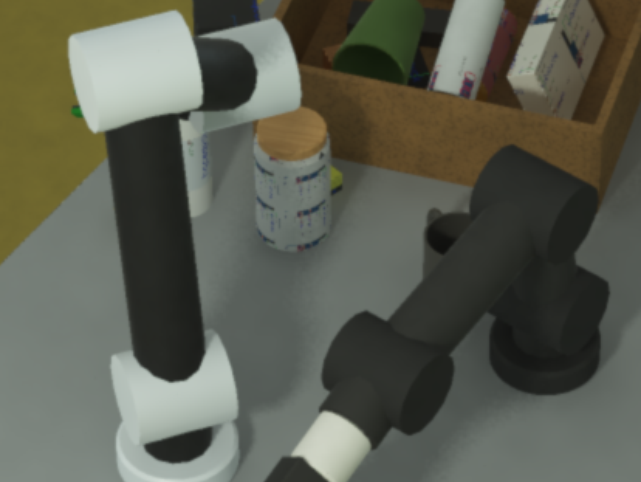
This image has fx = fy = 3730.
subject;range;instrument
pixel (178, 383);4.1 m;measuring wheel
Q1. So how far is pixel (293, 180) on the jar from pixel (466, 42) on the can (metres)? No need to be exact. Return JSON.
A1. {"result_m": 0.3}

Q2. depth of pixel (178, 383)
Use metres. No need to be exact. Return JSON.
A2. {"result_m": 4.1}

